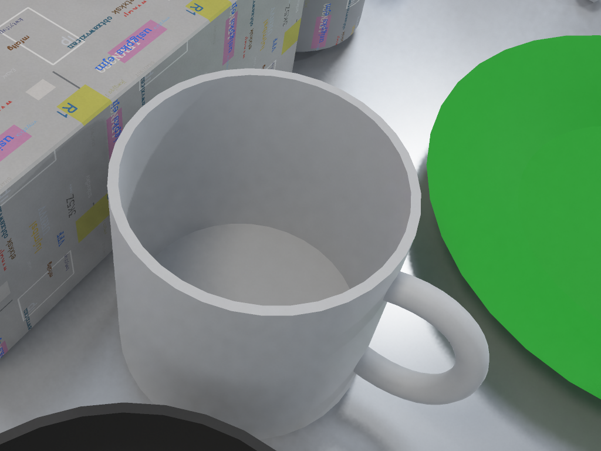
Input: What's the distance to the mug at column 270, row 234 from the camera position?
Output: 32.9 centimetres.
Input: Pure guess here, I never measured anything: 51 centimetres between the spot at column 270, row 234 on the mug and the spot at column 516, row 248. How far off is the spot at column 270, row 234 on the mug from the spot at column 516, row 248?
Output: I get 9.9 centimetres.
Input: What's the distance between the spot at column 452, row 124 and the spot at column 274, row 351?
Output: roughly 16.5 centimetres
